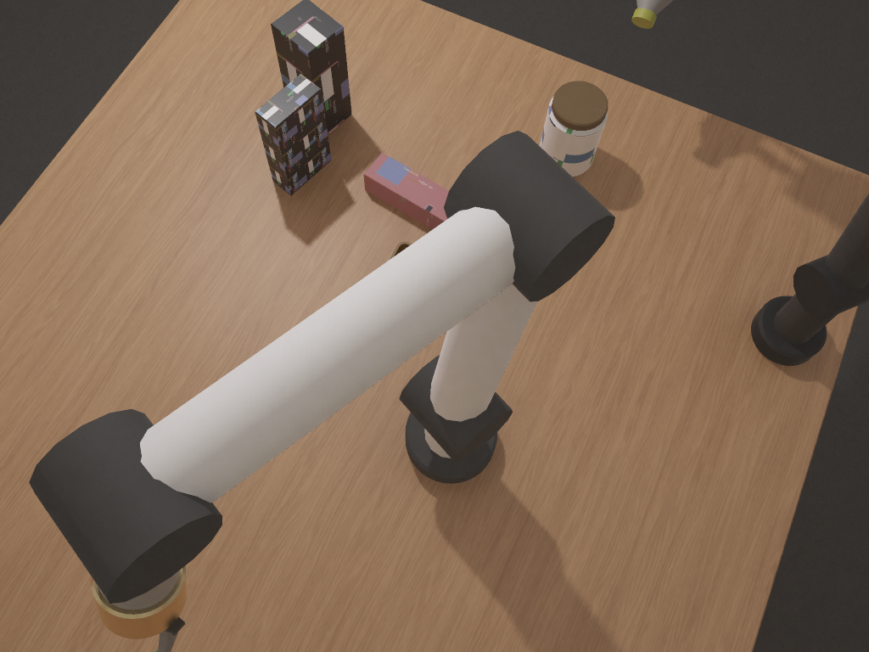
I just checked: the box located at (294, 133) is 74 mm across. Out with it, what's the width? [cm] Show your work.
Real size ≈ 7.4 cm (your figure)
There's nothing to calculate: the width is 7.4 cm.
